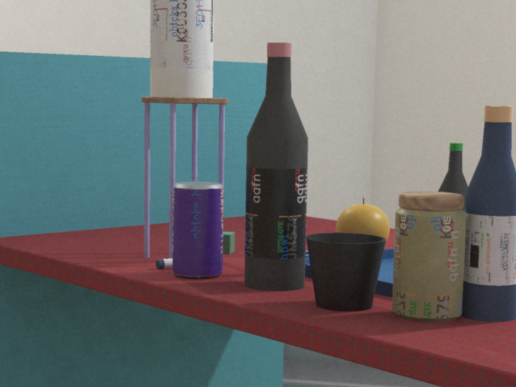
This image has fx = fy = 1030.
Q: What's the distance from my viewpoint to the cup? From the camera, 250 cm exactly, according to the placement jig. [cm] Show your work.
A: Distance: about 250.0 cm, as given
So the depth is 250.0 cm.
